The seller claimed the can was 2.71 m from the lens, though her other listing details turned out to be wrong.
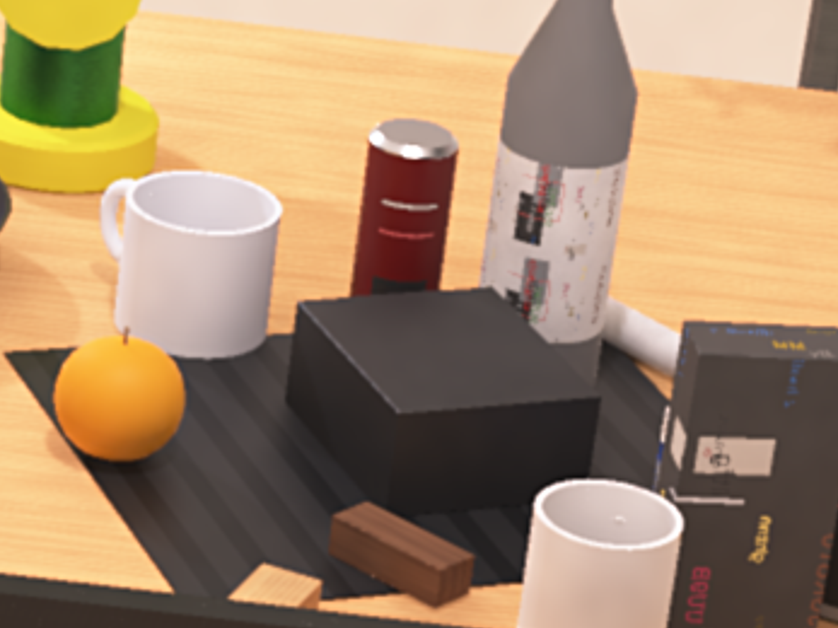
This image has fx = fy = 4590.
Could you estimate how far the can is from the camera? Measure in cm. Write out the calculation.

Real size ~ 5.1 cm
Edge pixels: (360, 204), (446, 215)
Size in the image = sqrt((446 - 360)**2 + (215 - 204)**2) = 87 px
Distance from the camera = focal length * real size / size in the image = 4590 * 5.1 / 87 = 269.1 cm
